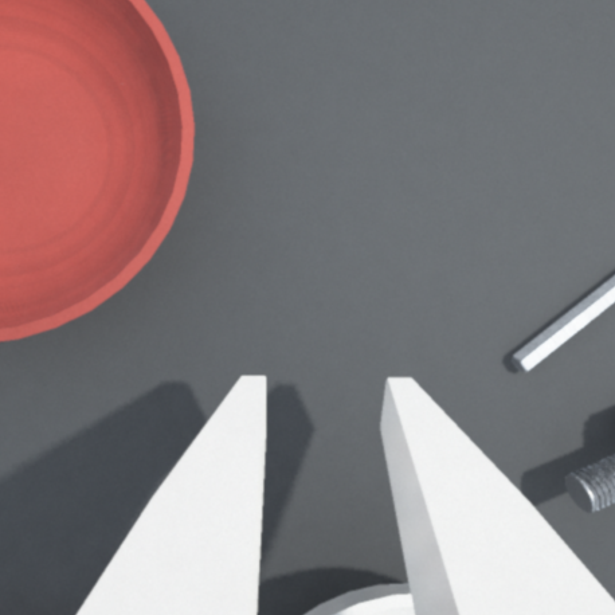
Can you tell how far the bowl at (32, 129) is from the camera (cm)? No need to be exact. 14 centimeters.
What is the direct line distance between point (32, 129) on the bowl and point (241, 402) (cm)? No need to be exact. 10 centimeters.
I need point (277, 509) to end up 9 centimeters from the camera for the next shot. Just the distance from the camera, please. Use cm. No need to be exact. 16 centimeters.
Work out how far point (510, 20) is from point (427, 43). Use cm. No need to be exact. 3 centimeters.
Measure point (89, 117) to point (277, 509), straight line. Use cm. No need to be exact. 13 centimeters.
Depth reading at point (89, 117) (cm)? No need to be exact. 15 centimeters.
